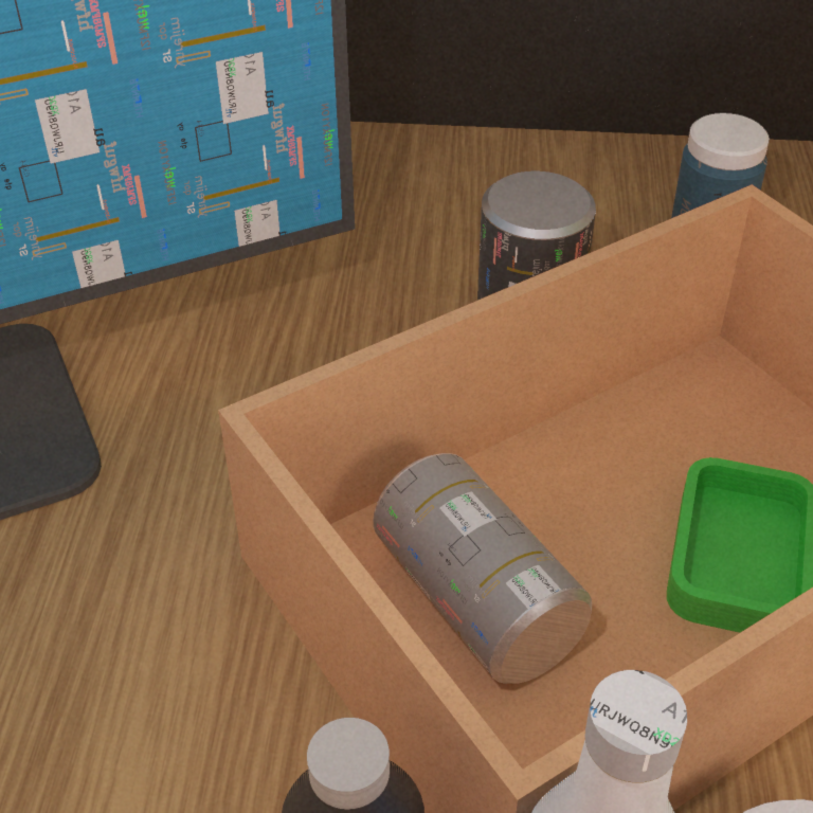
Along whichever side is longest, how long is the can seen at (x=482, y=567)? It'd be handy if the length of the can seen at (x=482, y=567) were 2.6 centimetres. 13.3 centimetres.
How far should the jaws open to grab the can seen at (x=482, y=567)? 6.4 centimetres.
